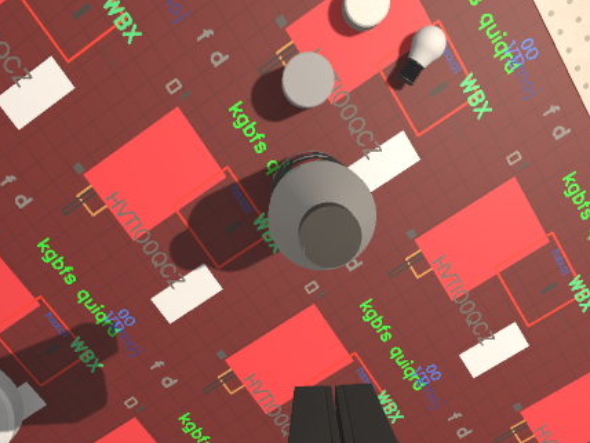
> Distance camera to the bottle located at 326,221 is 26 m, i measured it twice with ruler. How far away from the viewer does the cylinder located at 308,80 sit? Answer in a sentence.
I'd estimate 38.1 centimeters.
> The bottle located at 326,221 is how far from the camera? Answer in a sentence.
I think there's been a mix-up: it looks like 26.5 centimeters, not 26 m.
